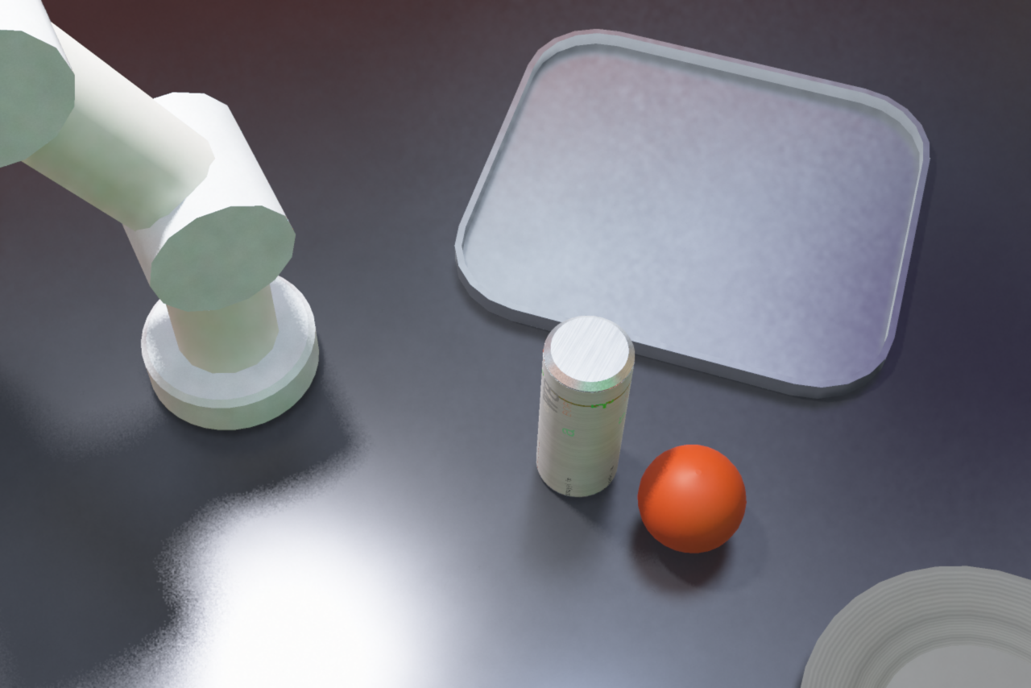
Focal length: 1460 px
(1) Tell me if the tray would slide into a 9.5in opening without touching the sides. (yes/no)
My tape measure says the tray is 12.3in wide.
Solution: No.
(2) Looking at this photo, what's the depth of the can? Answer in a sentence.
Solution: The camera is 33in from the can.
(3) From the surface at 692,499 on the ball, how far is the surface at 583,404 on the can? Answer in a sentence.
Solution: I get 3.6in.
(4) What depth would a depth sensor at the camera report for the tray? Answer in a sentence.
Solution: The camera is 42in from the tray.
